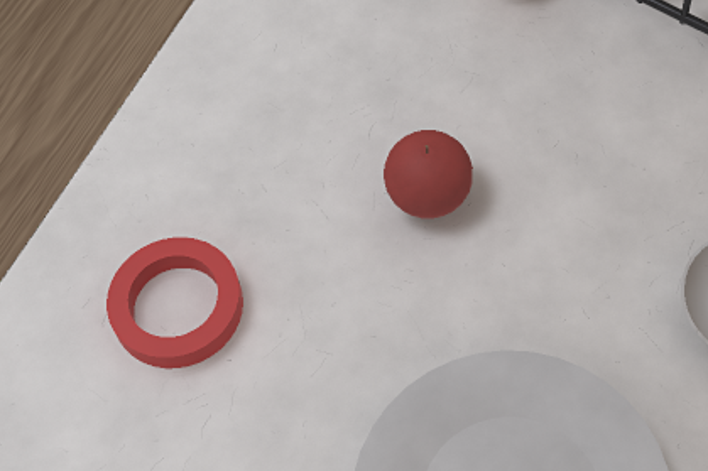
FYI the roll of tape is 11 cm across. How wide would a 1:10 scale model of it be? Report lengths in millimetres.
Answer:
That comes to 11 millimetres.
